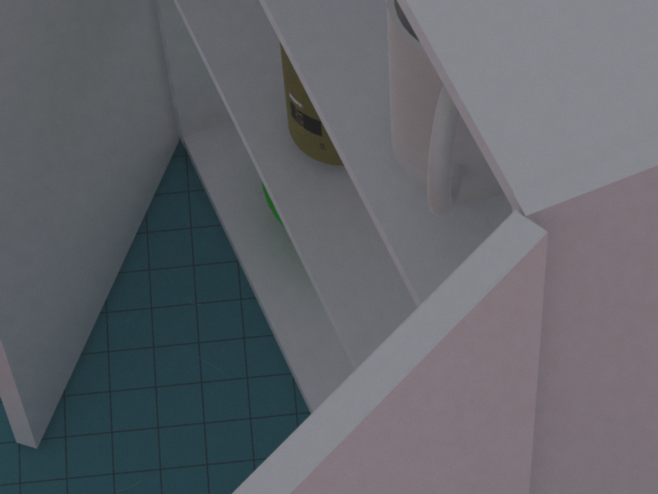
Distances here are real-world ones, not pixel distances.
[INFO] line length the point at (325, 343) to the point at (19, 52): 325 mm
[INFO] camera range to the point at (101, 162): 1393 mm
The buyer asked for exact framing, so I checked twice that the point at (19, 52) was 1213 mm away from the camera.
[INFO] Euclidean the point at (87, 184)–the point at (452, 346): 648 mm
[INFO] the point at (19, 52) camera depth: 1213 mm
